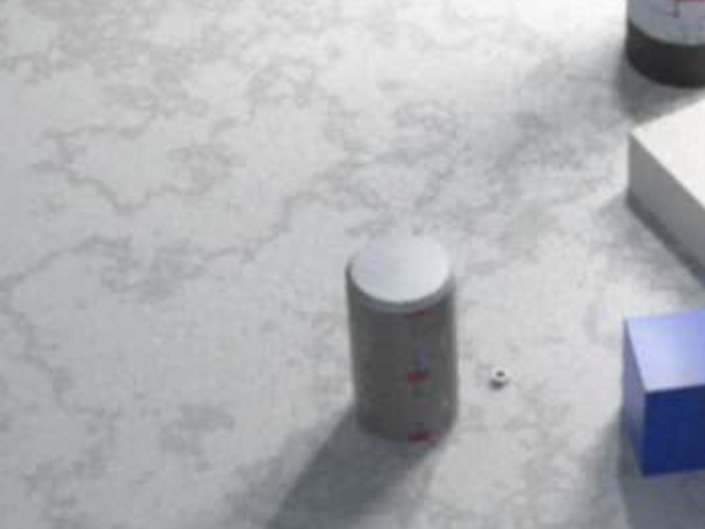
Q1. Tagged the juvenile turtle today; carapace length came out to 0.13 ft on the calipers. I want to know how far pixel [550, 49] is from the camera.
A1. Looks like 6.6 ft.

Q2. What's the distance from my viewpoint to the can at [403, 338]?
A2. It's 5.5 ft away.

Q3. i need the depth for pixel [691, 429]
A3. Depth: 5.5 ft.

